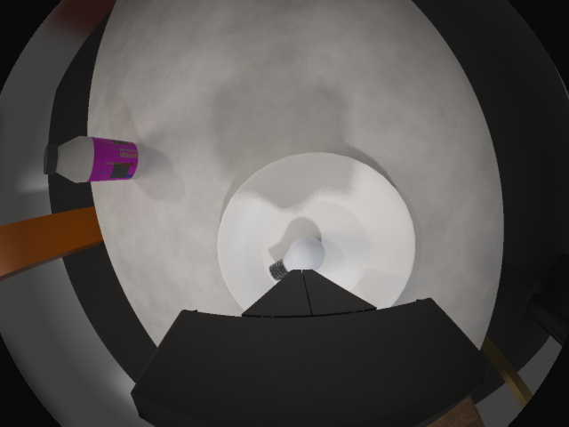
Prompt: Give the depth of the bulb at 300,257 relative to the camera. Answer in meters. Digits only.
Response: 0.152

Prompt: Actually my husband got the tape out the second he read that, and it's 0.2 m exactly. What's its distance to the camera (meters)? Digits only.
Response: 0.2

